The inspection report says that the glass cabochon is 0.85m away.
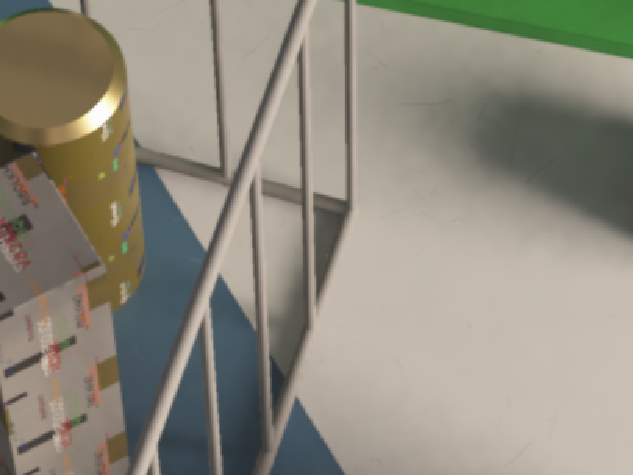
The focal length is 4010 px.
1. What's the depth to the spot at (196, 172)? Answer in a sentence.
The spot at (196, 172) sits about 1.45m away.
